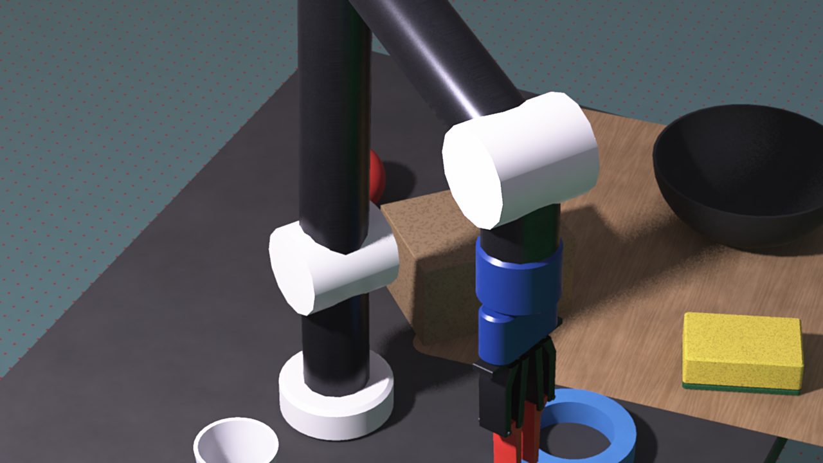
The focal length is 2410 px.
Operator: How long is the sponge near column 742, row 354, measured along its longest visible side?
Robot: 0.11 meters
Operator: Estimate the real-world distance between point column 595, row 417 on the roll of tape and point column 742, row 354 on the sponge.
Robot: 0.15 meters
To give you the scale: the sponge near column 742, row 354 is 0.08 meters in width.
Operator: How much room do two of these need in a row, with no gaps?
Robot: 0.16 meters
